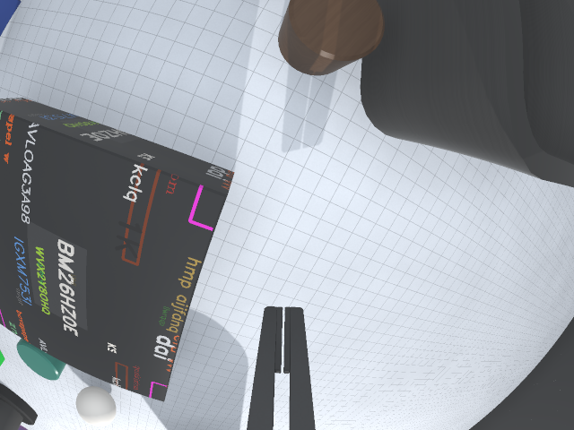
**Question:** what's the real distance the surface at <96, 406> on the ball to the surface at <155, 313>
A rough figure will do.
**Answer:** 17 cm.

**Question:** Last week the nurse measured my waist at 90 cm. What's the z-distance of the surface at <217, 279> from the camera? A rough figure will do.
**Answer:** 14 cm.

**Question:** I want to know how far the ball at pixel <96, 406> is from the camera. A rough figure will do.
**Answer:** 15 cm.

